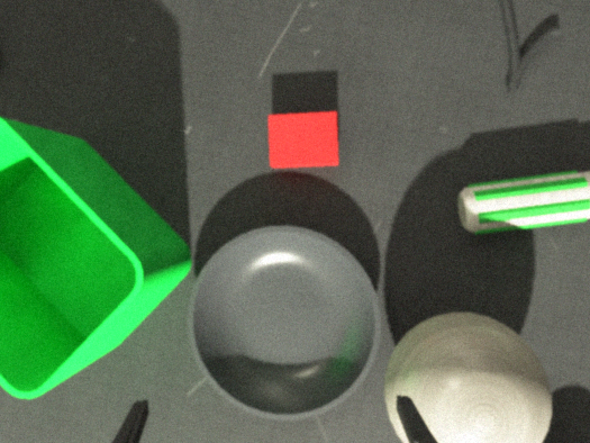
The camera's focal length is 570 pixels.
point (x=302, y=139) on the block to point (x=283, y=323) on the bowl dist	99 millimetres
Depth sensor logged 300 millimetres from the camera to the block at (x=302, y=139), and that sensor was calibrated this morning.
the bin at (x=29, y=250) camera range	326 millimetres
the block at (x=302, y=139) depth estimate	300 millimetres
